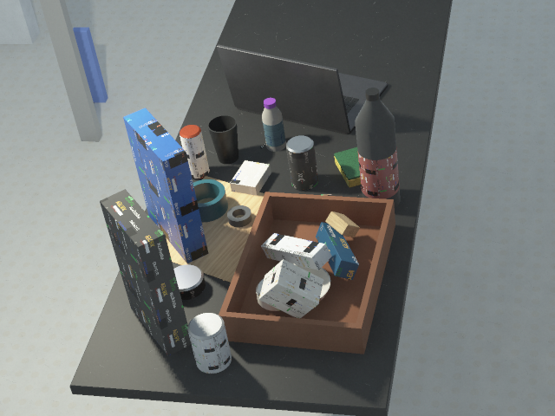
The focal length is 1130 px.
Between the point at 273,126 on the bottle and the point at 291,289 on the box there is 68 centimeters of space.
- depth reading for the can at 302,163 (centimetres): 272
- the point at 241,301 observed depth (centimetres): 249
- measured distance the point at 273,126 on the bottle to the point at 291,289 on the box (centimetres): 68
